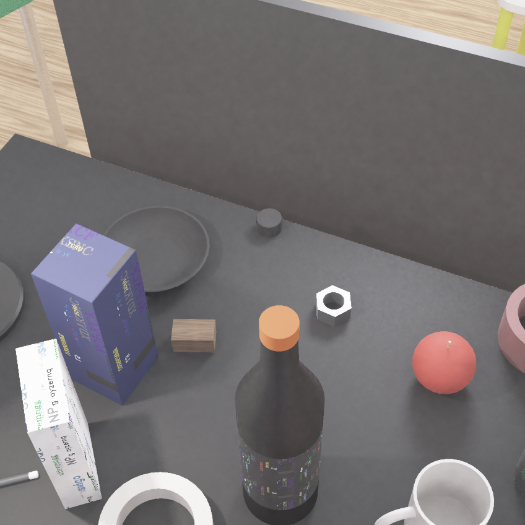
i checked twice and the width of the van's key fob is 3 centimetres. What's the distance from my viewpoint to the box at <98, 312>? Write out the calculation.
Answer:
Real size ≈ 10.1 cm
Edge pixels: (52, 332), (145, 297)
Size in pixels = √((145 − 52)² + (332 − 297)²) = 99 px
Focal length ≈ 870 px
Distance = focal length × real size ÷ size in pixels = 870 × 10.1 ÷ 99 = 88.8 cm
